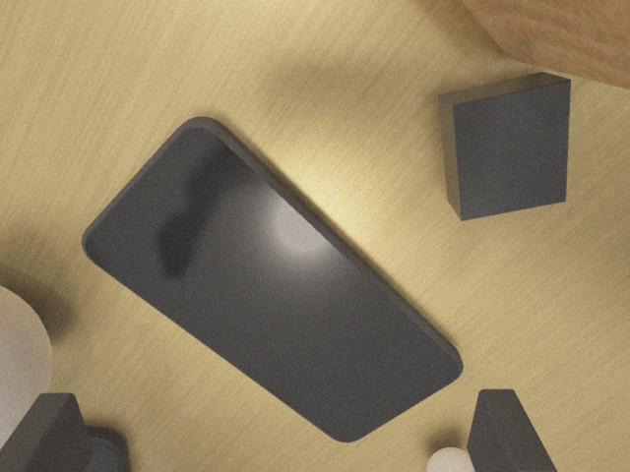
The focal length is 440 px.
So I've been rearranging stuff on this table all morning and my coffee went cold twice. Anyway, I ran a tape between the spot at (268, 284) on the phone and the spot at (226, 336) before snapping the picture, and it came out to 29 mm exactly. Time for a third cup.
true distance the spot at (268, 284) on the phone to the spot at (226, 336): 29 mm
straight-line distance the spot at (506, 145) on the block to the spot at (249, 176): 76 mm
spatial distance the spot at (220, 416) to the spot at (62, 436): 95 mm
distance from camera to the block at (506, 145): 123 mm
